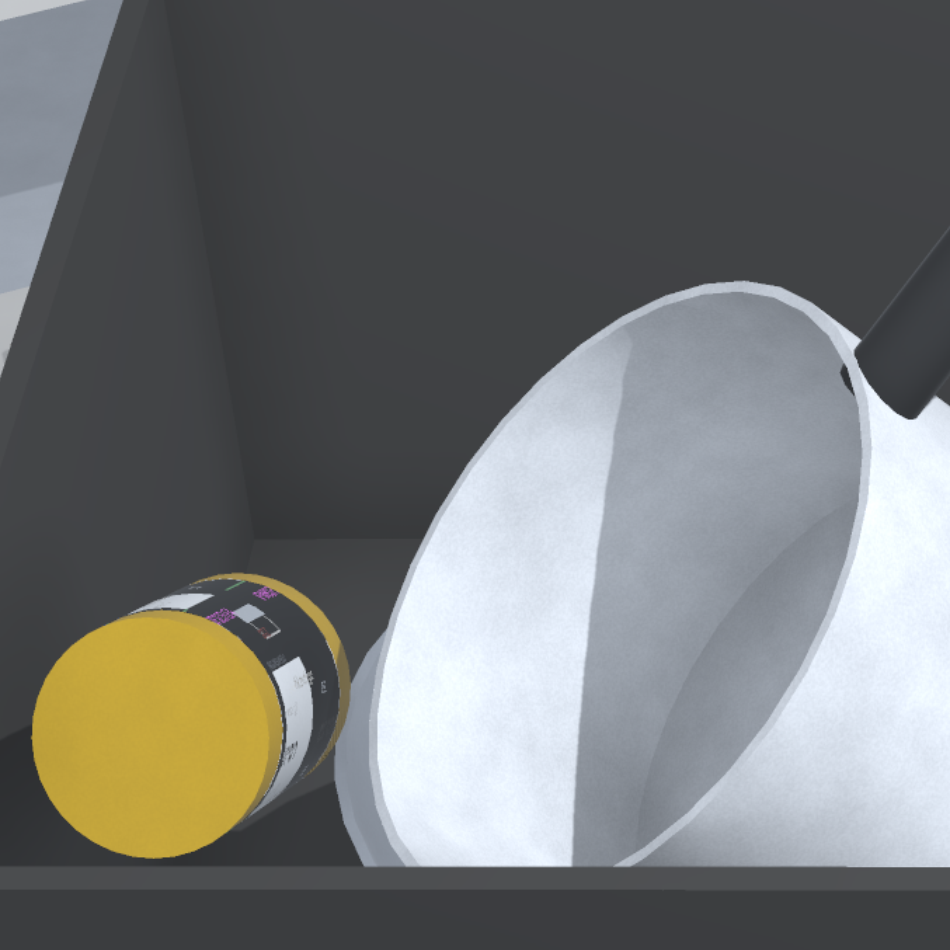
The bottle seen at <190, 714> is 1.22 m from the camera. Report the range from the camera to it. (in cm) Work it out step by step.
Distance from the camera = 122.0 cm (as stated)
There's nothing to calculate: the depth is 122.0 cm.
